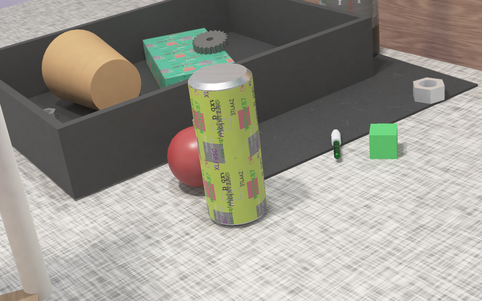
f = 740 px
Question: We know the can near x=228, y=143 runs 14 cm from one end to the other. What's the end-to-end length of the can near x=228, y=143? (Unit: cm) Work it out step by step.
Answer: Physical size = 14.0 cm, as given
There's nothing to calculate: the length is 14.0 cm.
